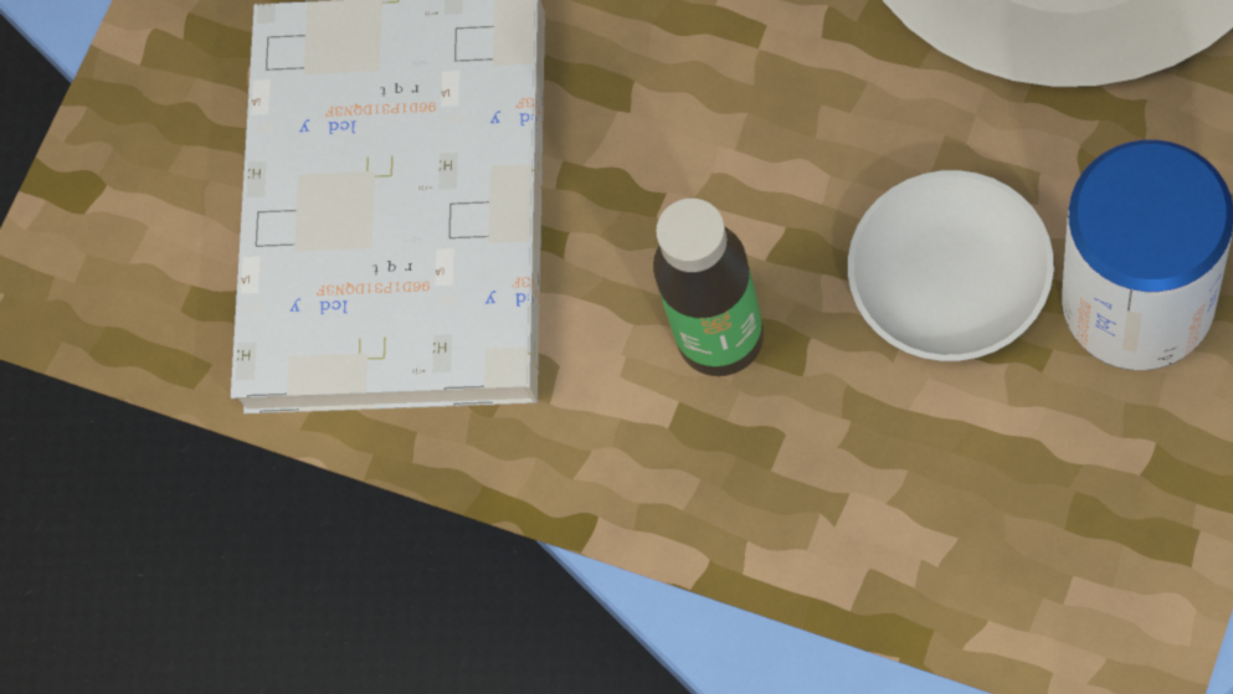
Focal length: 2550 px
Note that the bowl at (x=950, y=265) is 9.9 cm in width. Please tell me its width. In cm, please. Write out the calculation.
True span = 9.9 cm (given)
There's nothing to calculate: the width is 9.9 cm.
